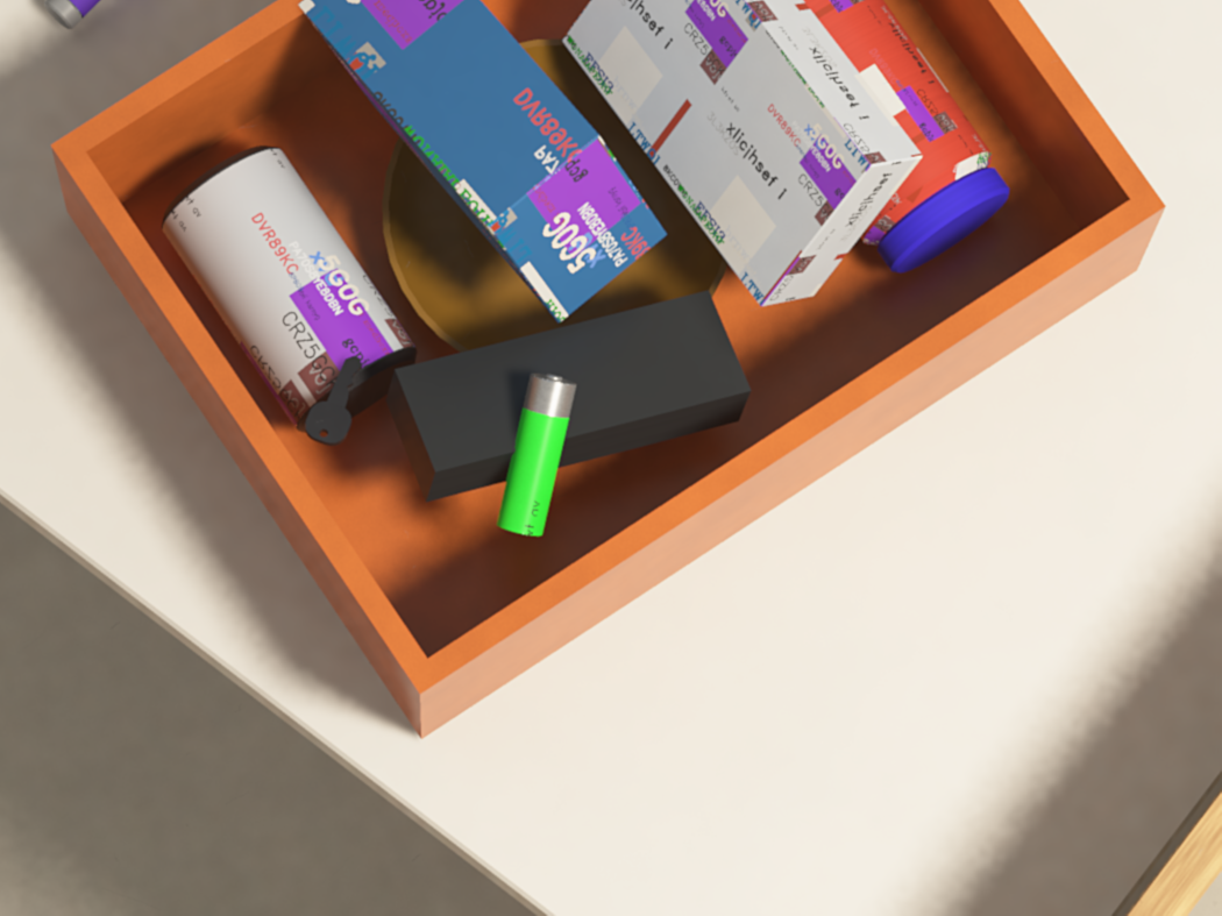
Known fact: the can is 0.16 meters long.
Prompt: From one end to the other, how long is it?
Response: 0.16 meters.

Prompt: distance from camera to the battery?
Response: 3.37 meters.

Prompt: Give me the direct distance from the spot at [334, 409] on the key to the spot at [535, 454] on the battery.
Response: 0.12 meters.

